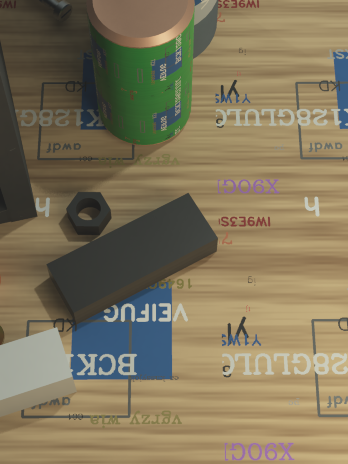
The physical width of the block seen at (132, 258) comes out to 4 centimeters.
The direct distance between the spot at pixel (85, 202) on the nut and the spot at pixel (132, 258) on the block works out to 6 centimeters.
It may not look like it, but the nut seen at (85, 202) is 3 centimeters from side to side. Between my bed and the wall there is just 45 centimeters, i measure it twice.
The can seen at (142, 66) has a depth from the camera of 65 centimeters.
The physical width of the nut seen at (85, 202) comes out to 3 centimeters.
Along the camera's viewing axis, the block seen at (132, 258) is 68 centimeters out.
